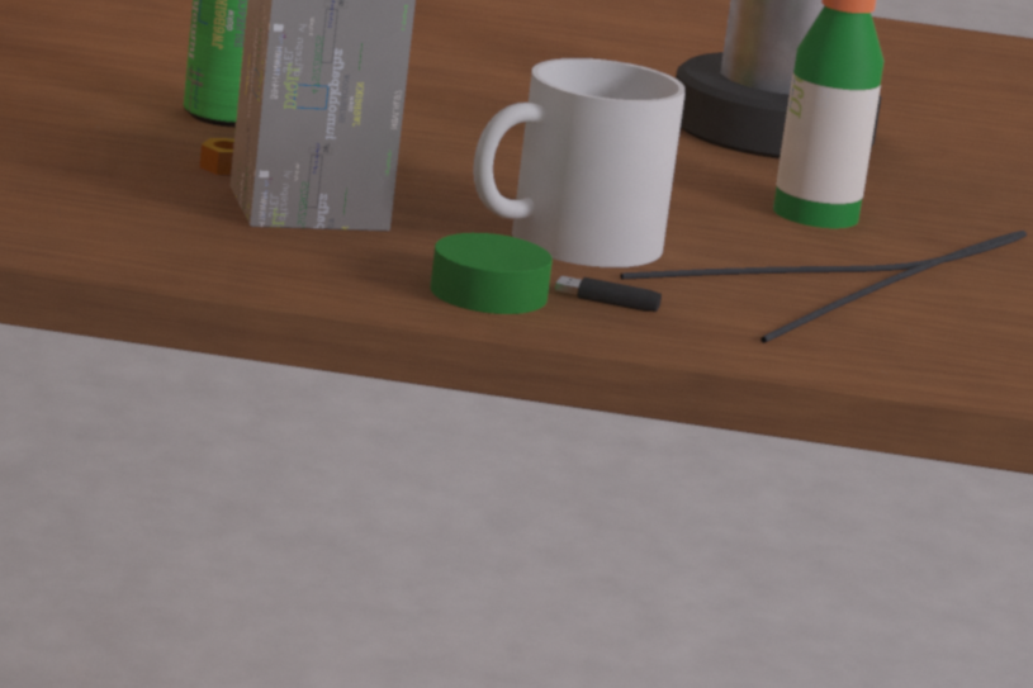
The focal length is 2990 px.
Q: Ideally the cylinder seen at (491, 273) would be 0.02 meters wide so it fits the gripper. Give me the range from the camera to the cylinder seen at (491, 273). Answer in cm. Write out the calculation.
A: Physical size ≈ 5.9 cm
Edge pixels: (432, 266), (549, 280)
Apparent size = √((549 − 432)² + (280 − 266)²) = 118 px
Distance = focal length × physical size ÷ apparent size = 2990 × 5.9 ÷ 118 = 149.5 cm
